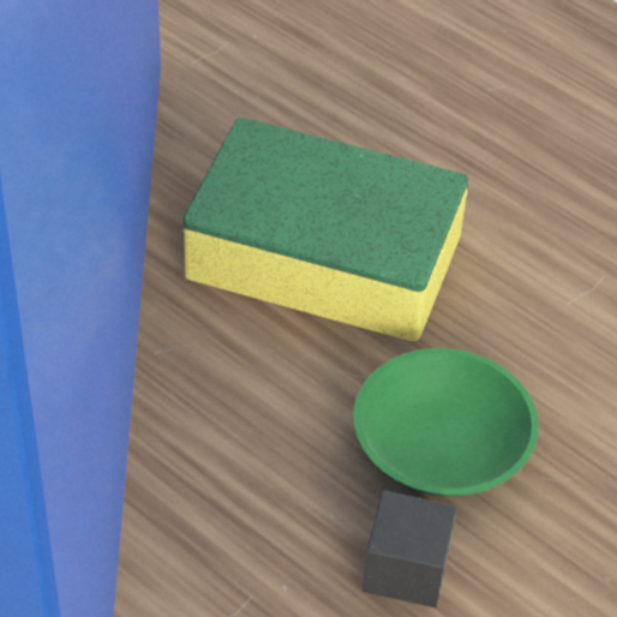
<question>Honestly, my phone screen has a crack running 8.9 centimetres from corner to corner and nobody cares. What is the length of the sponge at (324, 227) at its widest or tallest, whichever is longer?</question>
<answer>About 11.7 centimetres, I think.</answer>
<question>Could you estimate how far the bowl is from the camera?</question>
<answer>77 centimetres.</answer>
